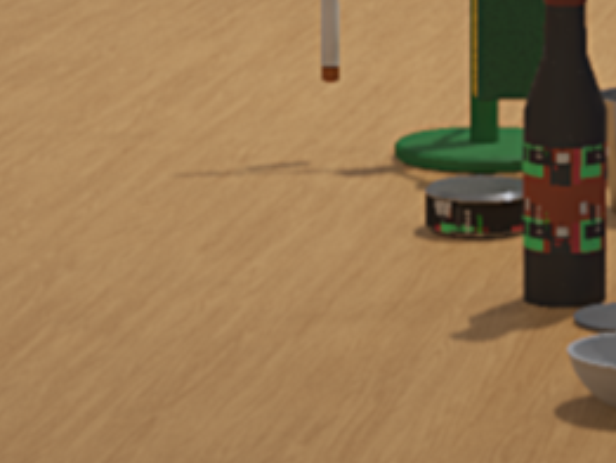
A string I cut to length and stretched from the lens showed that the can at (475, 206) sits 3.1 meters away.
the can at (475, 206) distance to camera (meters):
3.1
